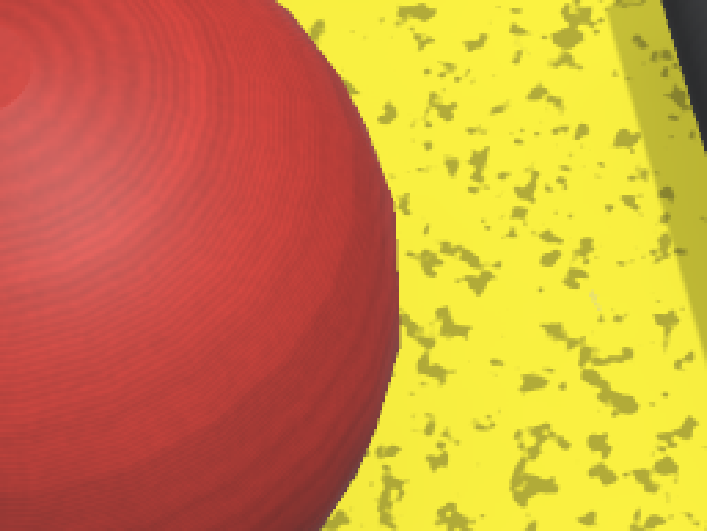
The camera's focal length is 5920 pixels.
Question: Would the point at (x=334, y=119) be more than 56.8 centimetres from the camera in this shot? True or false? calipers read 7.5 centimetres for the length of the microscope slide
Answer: False.

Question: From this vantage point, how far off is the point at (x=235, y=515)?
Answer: 43.4 centimetres.

